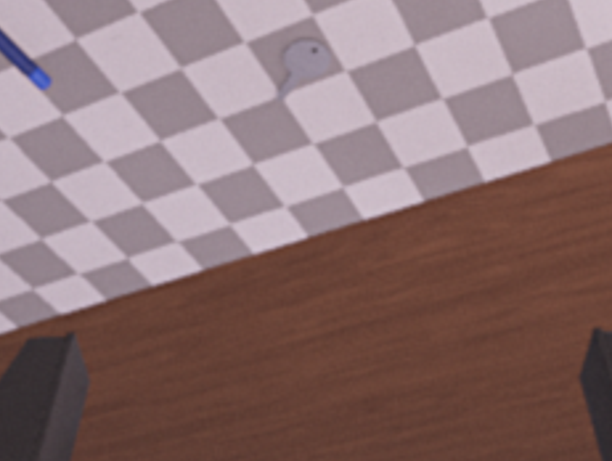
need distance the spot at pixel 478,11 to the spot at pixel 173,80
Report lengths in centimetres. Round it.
18
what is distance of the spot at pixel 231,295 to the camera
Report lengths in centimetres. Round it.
205
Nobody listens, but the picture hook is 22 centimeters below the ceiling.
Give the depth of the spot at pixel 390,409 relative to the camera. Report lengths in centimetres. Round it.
241
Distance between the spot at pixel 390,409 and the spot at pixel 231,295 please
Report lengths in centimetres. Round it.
64
